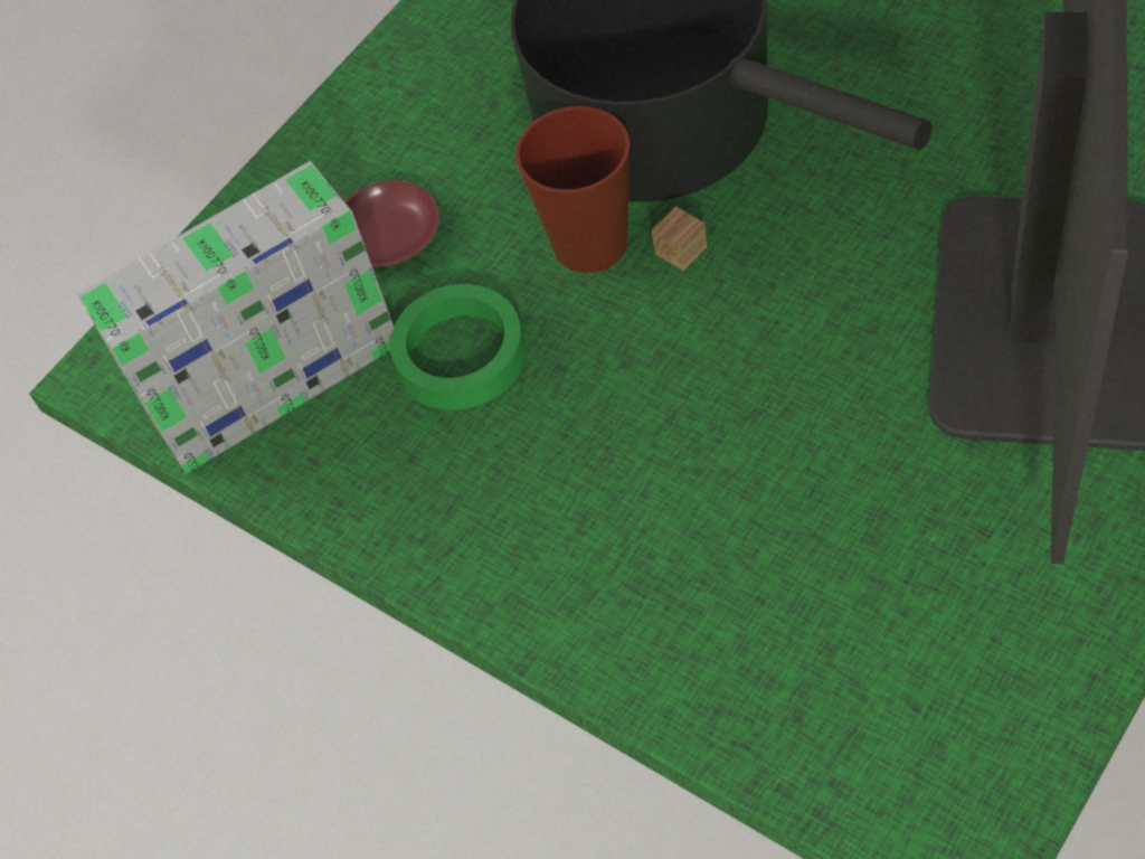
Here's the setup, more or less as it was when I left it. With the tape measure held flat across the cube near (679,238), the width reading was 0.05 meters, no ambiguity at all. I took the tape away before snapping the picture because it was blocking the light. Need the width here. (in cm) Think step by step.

Real span = 5.0 cm (given)
Answer: 5.0 cm
